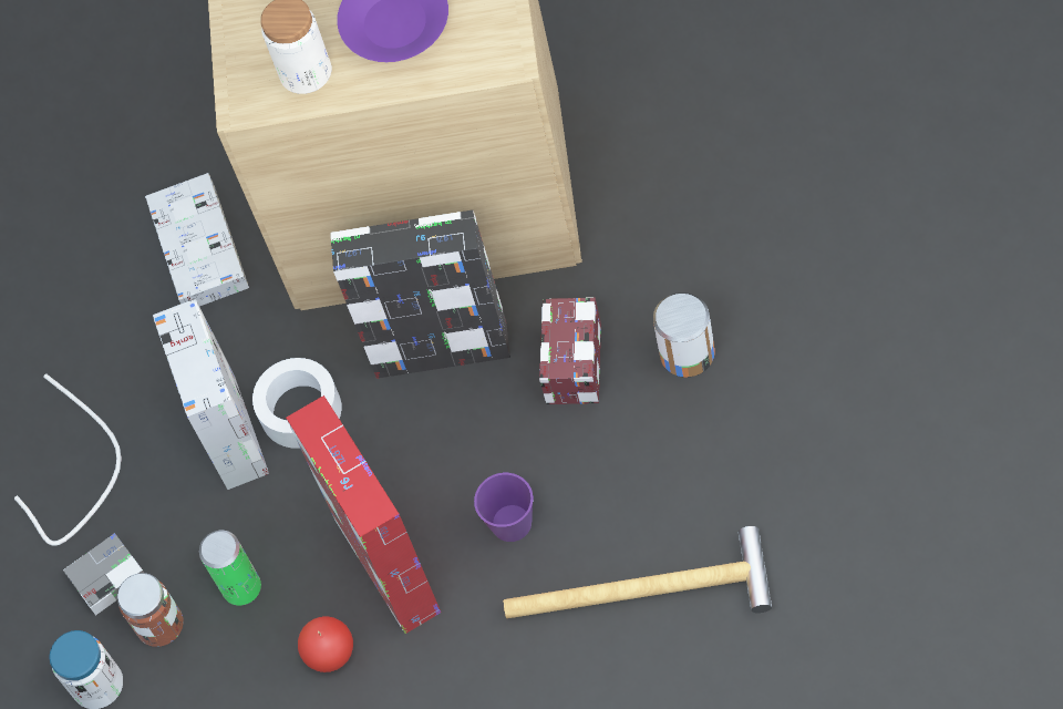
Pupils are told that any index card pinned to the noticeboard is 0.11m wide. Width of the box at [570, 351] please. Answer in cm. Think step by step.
Depth ≈ 356.3 cm
Opposite edges: (540, 350), (600, 351)
Size in the image = √((600 - 540)² + (351 - 350)²) = 60 px
Focal length ≈ 2690 px
Real size = depth · size in the image / focal length = 356.3 · 60 / 2690 = 7.9 cm
